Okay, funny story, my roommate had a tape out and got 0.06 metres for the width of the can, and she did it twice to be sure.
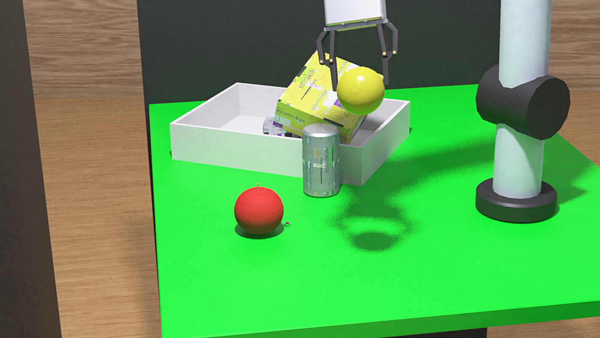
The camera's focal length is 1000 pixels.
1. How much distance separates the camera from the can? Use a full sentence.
In camera coordinates, the can has a depth of 1.66 metres.
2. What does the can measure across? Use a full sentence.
The width across the can works out to 0.06 metres.
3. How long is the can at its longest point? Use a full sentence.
The overall length of the can works out to 0.12 metres.
